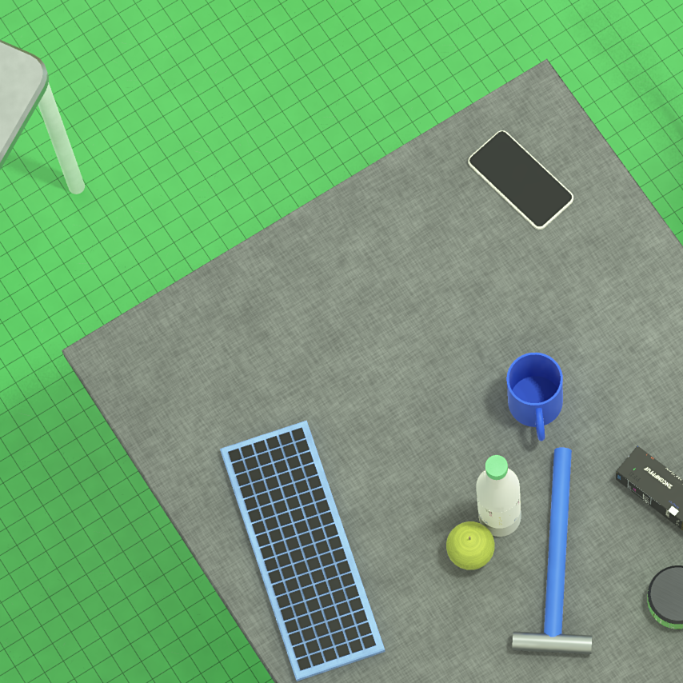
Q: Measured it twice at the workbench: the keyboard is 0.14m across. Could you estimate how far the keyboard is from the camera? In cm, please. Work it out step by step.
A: Real size ≈ 14.0 cm (your figure)
Edges: (258, 565), (346, 535)
Apparent size = sqrt((346 - 258)^2 + (565 - 535)^2) = 93 px
Focal length ≈ 3330 px
Depth = focal length * real size / apparent size = 3330 * 14.0 / 93 = 501.3 cm
